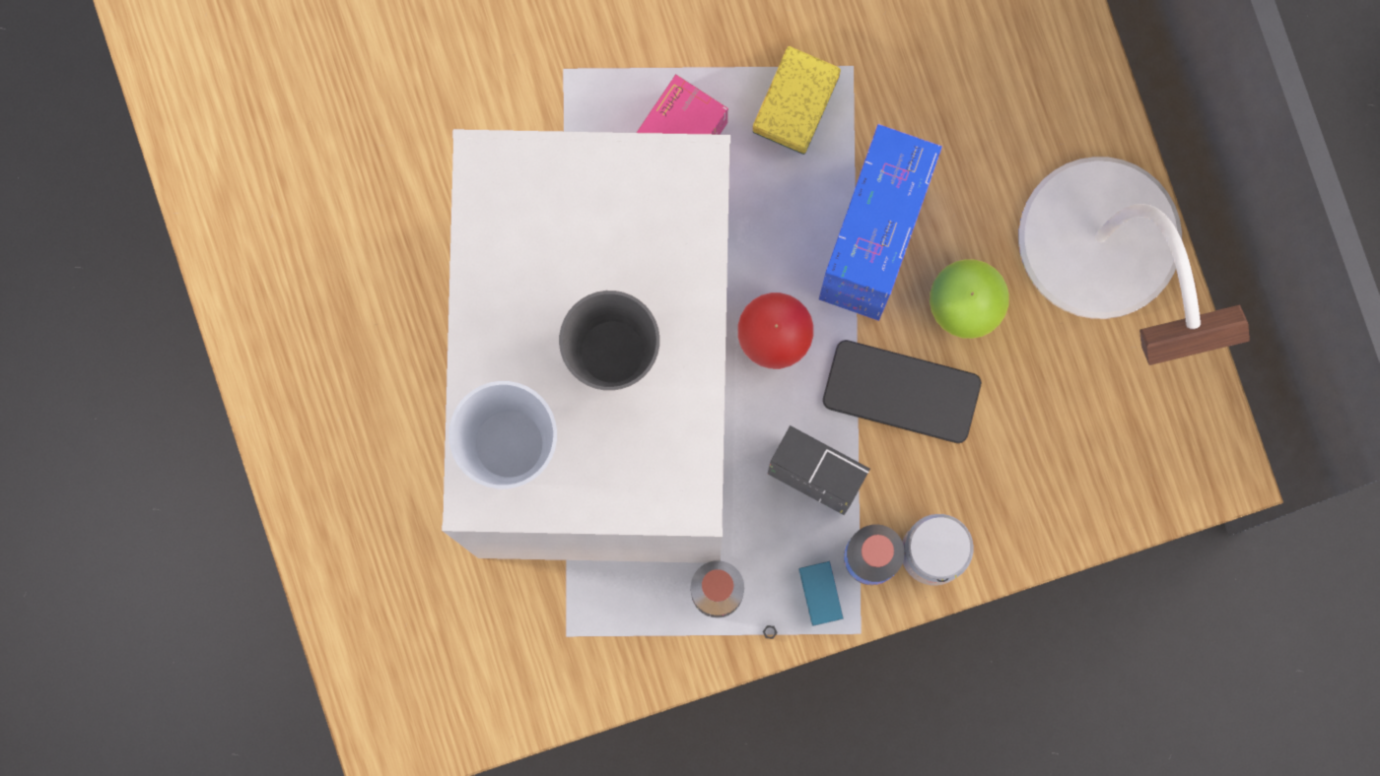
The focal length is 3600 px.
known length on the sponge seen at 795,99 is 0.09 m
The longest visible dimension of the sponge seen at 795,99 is 0.09 m.
